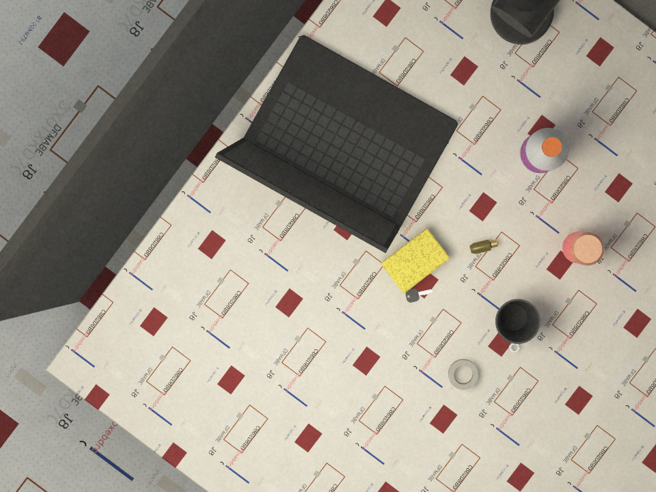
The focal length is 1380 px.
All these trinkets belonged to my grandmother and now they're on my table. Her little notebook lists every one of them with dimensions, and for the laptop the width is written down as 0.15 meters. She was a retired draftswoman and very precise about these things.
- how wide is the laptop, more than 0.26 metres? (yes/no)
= no
